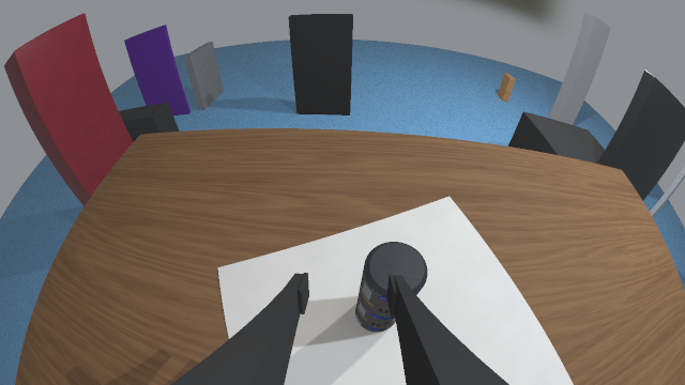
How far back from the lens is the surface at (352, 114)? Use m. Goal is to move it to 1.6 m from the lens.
1.983 m.

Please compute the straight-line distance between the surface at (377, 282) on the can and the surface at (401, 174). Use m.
0.311 m.

